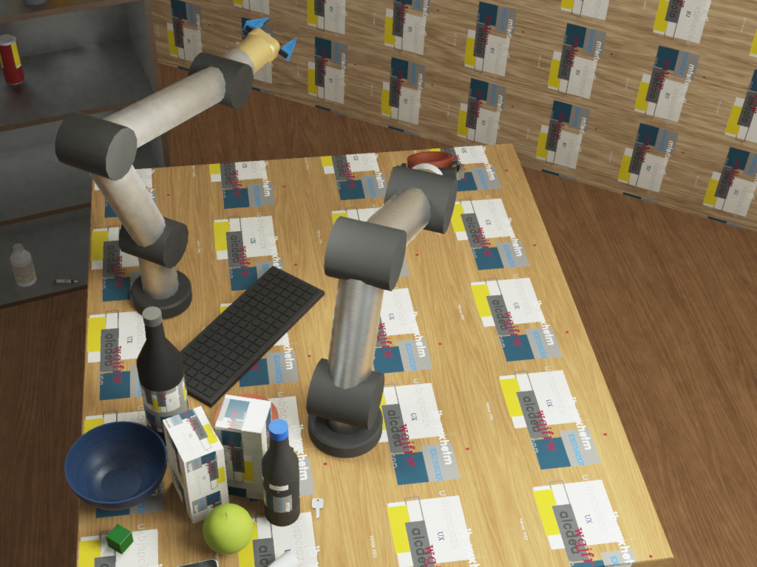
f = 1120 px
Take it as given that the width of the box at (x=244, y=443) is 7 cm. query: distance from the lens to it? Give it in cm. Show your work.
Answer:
Physical span = 7.0 cm (from the question)
Opposite edges: (222, 445), (267, 449)
Apparent span = √((267 - 222)² + (449 - 445)²) = 45 px
Distance from the camera = focal length × physical span / apparent span = 1120 × 7.0 / 45 = 174.2 cm
